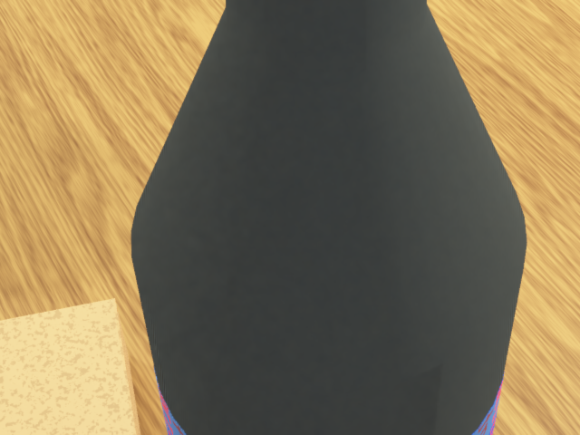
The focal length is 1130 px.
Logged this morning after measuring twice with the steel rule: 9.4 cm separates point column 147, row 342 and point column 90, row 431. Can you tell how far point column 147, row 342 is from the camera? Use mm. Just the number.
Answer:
575
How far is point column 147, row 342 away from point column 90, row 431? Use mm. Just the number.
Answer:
94
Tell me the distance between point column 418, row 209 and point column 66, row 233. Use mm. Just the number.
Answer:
413
